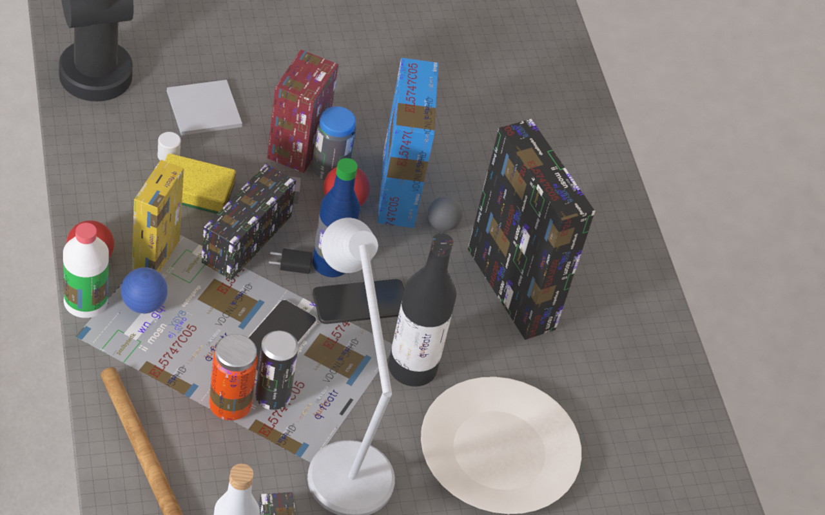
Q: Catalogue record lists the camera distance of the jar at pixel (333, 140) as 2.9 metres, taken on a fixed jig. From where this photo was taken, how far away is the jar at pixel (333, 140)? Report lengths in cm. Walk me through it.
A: Depth = 290.0 cm (your figure)
There's nothing to calculate: the depth is 290.0 cm.
